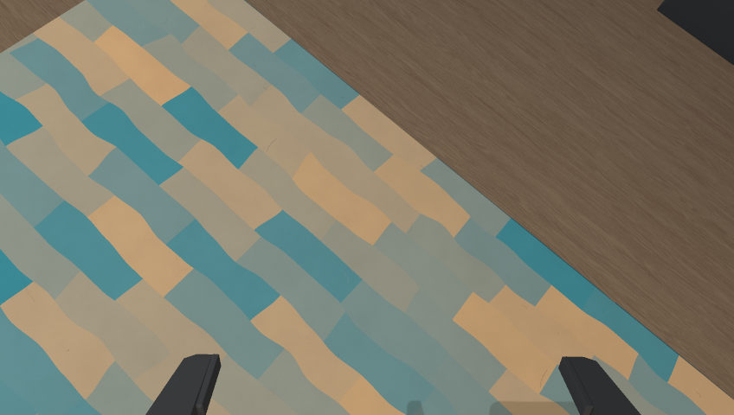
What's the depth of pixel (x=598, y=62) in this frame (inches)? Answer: 57.3
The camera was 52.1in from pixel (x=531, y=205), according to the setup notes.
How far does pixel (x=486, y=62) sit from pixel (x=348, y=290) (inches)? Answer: 50.8
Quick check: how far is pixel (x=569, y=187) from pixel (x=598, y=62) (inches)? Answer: 19
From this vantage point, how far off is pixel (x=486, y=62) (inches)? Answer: 57.9
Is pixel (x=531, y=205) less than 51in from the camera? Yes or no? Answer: no
